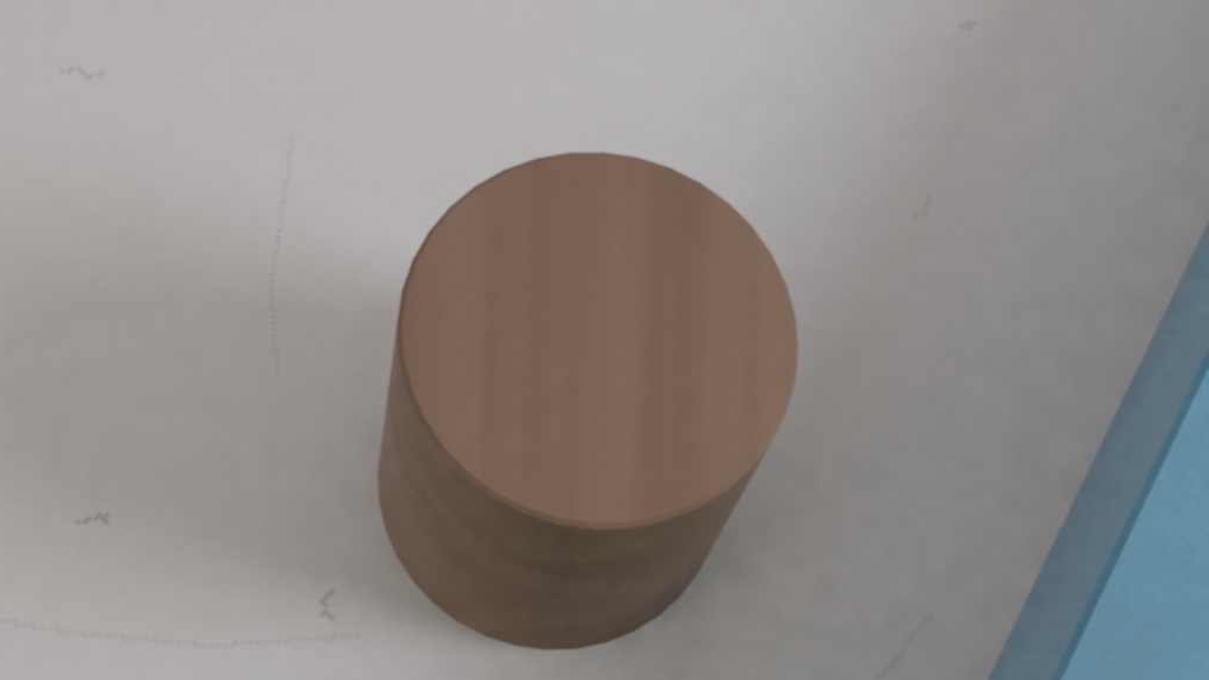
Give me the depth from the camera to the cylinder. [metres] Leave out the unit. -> 0.281
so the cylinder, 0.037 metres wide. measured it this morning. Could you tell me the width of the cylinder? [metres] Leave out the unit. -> 0.037
